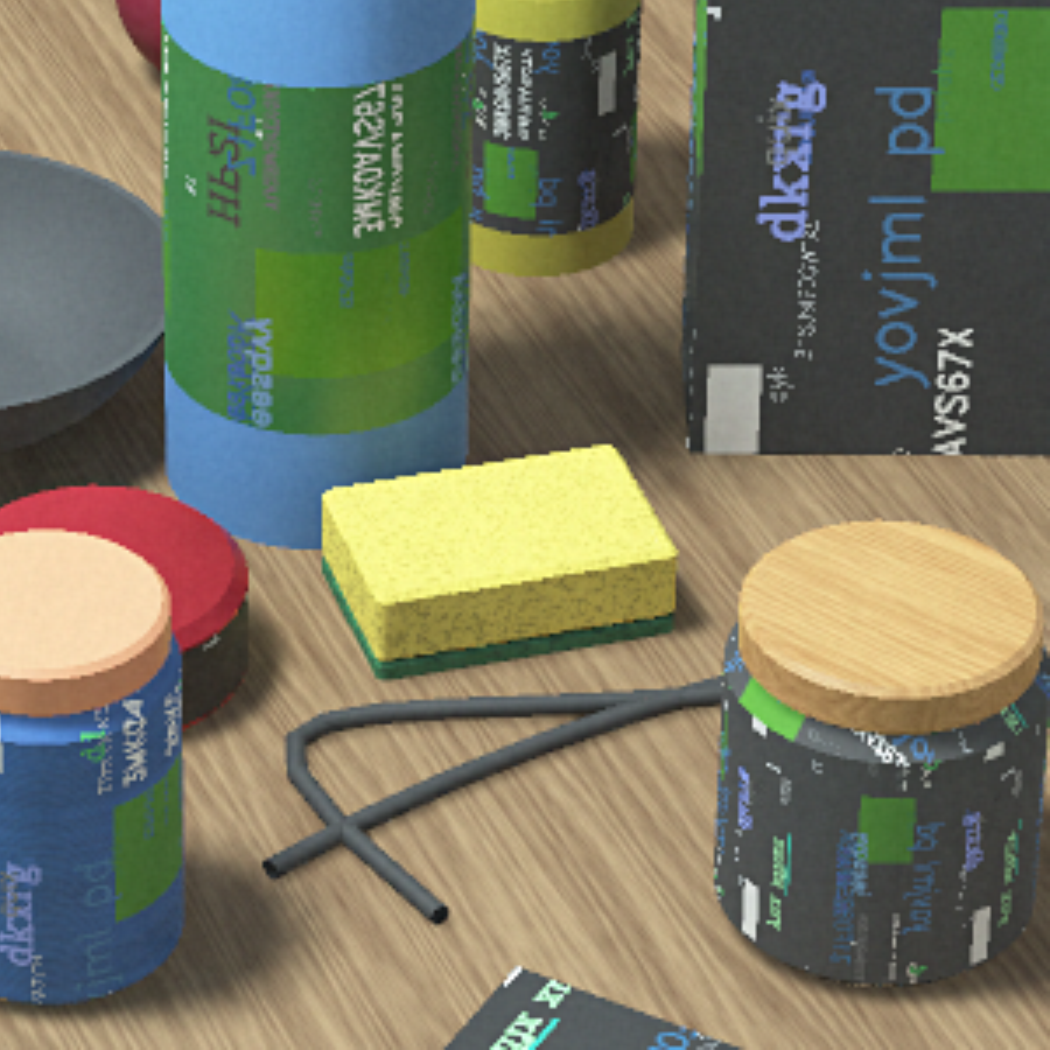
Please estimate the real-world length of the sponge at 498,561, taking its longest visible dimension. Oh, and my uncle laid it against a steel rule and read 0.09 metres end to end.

0.09 metres

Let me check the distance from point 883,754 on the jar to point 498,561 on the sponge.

0.18 metres

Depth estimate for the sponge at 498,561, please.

1.72 metres

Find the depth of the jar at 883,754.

1.56 metres

